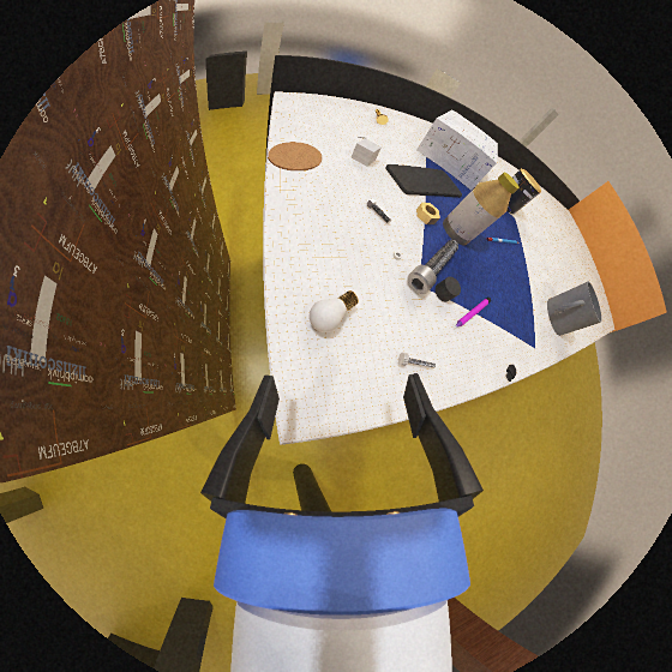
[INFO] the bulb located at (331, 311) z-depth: 21 cm
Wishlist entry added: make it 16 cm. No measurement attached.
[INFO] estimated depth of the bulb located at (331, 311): 21 cm
